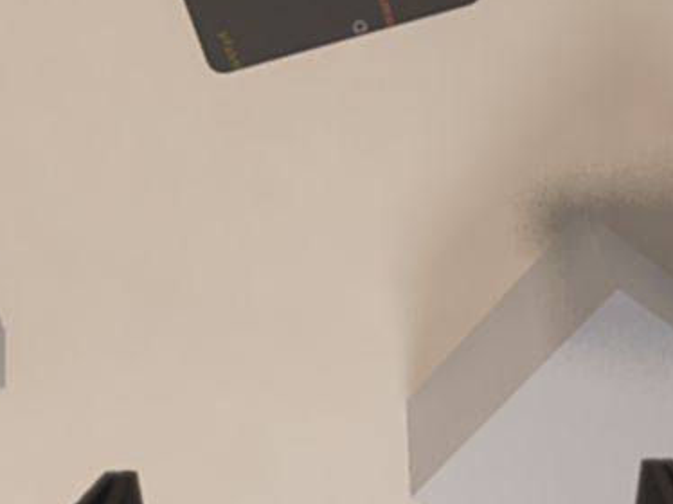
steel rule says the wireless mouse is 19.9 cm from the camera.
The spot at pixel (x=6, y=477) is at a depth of 23.6 cm.
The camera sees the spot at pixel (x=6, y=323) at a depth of 21.5 cm.
